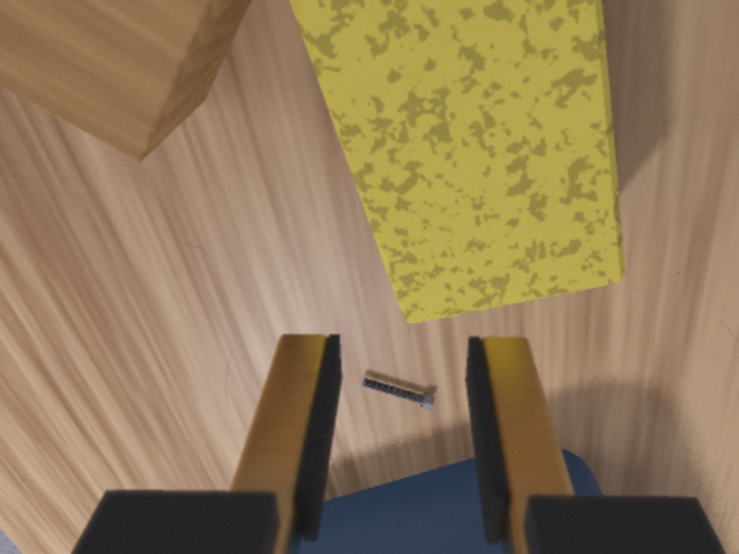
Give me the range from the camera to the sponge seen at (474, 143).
Its depth is about 14.7 cm.
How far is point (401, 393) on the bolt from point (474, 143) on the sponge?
That's roughly 12.7 cm.
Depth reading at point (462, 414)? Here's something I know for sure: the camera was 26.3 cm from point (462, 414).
The camera is 26.3 cm from point (462, 414).
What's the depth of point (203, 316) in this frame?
The depth is 24.3 cm.
